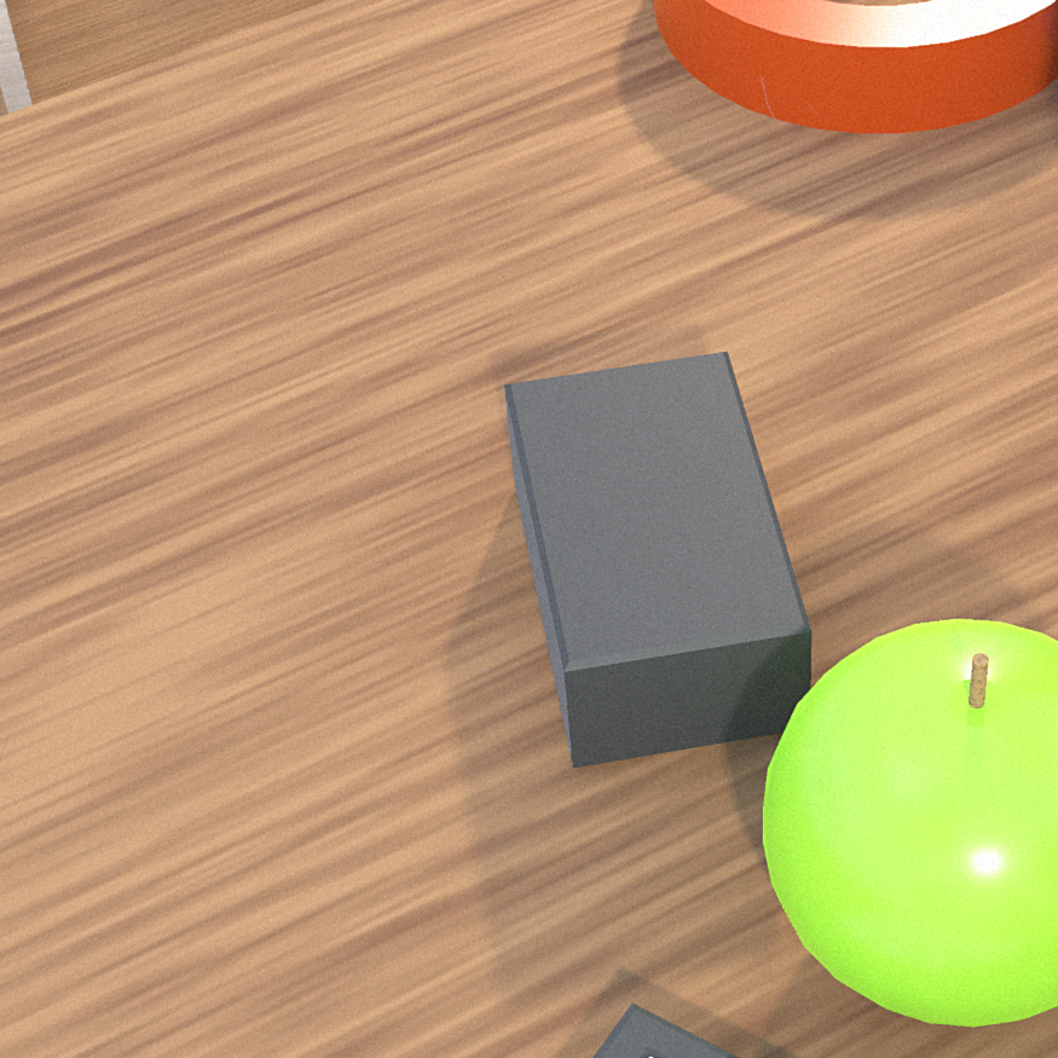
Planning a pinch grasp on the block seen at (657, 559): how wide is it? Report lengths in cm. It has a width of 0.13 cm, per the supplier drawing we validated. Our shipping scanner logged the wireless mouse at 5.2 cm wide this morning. It looks closer to 4.5 cm, so I'd double-check that 0.13 cm.
